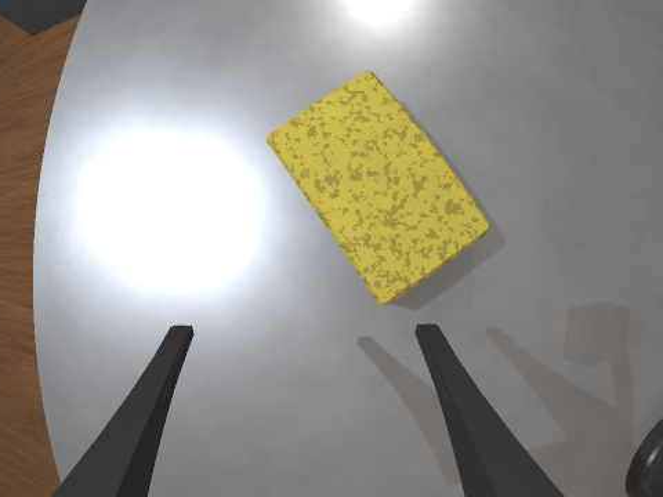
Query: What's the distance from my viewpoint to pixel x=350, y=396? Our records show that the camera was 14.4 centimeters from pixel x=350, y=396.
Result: 14.4 centimeters
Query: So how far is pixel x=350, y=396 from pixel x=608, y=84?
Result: 21.4 centimeters
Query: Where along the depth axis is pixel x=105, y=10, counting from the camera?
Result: 17 centimeters
